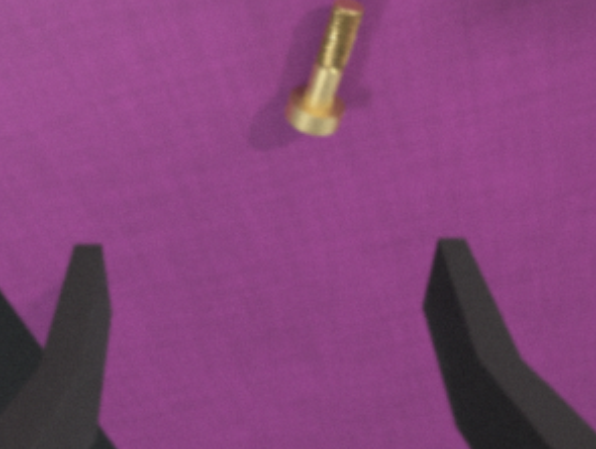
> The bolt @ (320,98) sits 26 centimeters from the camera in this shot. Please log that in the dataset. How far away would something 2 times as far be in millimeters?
520 mm
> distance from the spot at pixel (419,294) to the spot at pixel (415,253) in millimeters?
26 mm
